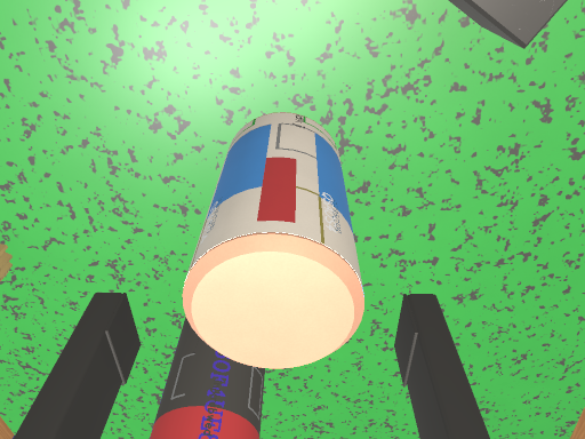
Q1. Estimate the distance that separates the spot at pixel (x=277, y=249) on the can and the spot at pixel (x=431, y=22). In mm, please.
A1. roughly 149mm

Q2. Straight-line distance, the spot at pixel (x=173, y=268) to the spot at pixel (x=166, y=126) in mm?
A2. roughly 104mm

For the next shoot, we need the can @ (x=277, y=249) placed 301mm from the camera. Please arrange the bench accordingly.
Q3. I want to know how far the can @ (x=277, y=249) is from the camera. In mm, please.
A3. roughly 140mm

